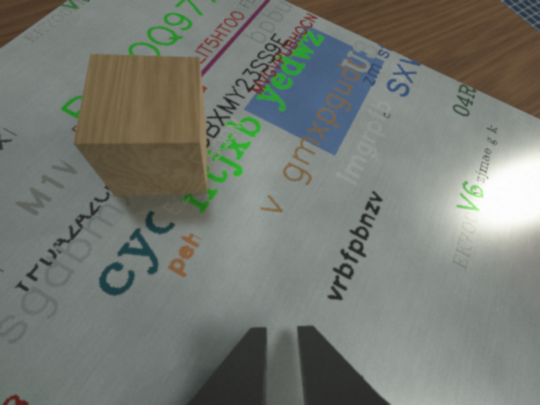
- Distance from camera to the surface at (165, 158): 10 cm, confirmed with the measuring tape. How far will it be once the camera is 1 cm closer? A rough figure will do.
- That comes to 9 cm.
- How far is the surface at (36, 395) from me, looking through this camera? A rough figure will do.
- 9 cm from the camera.
